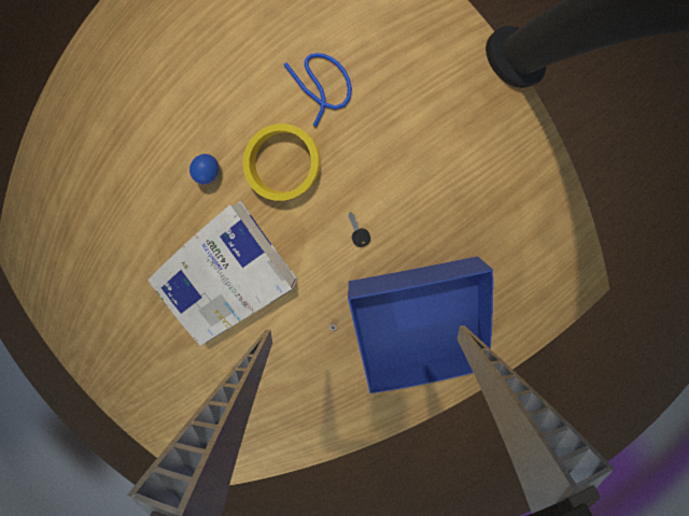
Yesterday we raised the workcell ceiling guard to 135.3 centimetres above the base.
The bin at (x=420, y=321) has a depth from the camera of 40.3 centimetres.
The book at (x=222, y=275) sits 35.6 centimetres from the camera.
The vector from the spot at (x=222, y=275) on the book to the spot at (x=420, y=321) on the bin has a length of 28.5 centimetres.
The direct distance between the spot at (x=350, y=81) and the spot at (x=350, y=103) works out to 2.9 centimetres.
